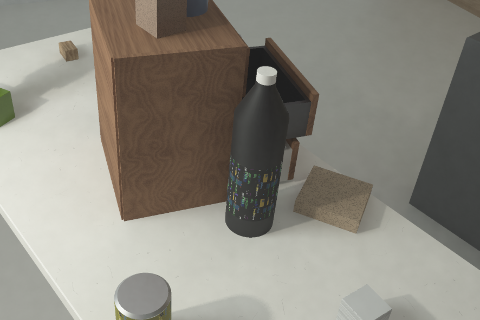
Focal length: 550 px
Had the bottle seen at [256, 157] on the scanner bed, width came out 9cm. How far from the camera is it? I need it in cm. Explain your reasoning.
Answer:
Actual size ≈ 9.0 cm (as stated)
Opposite edges: (230, 149), (283, 154)
Apparent size = sqrt((283 - 230)^2 + (154 - 149)^2) = 53 px
Depth = focal length * actual size / apparent size = 550 * 9.0 / 53 = 93.4 cm
